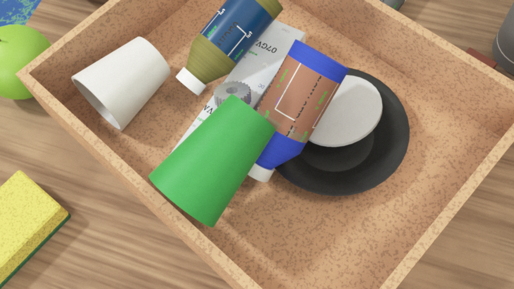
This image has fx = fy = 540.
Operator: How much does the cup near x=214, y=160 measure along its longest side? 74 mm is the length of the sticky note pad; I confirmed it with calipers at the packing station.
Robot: Looks like 98 mm.
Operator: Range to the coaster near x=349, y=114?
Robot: 530 mm or so.
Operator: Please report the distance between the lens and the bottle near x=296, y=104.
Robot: 470 mm.
